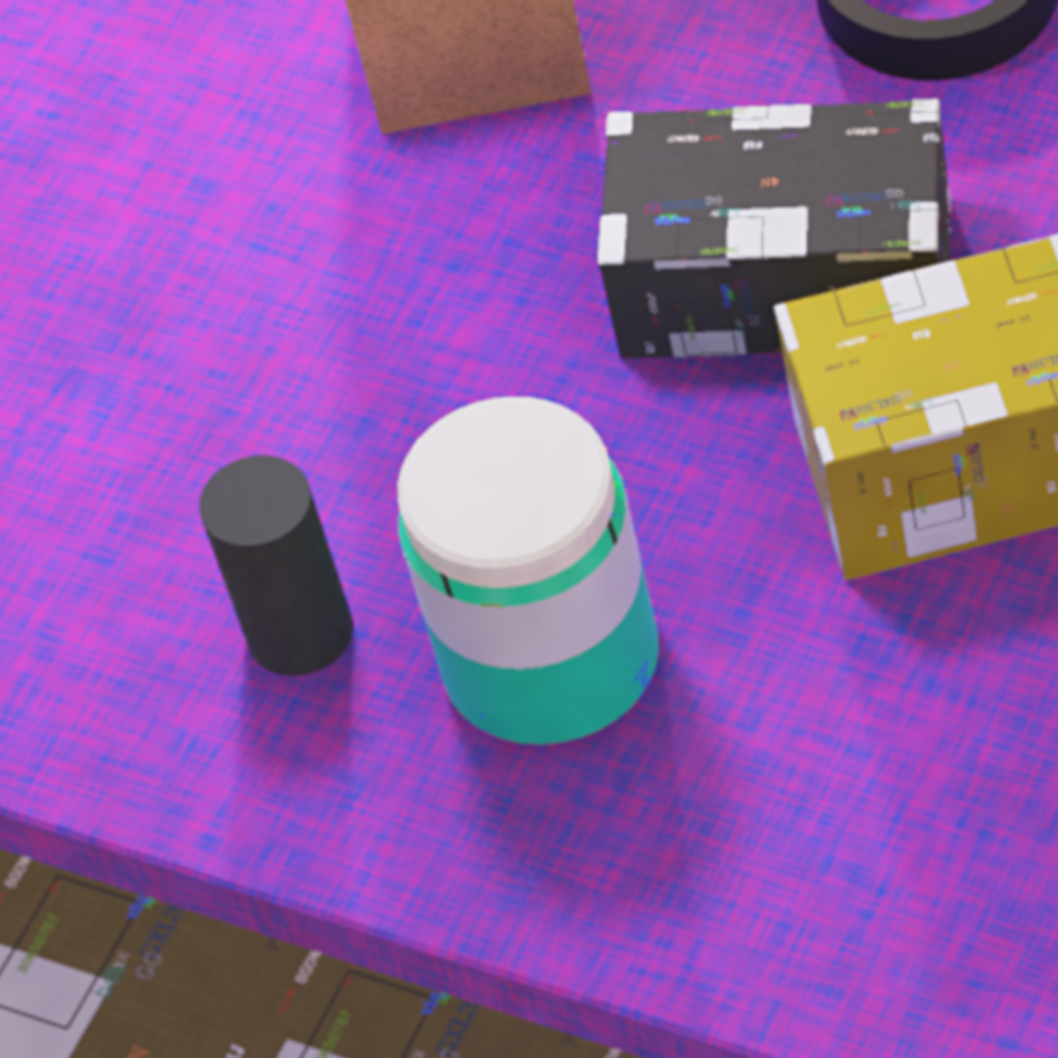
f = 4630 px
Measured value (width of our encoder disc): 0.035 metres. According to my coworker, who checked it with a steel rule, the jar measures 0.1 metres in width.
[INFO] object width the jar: 0.1 metres.
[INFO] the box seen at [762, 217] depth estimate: 2.22 metres.
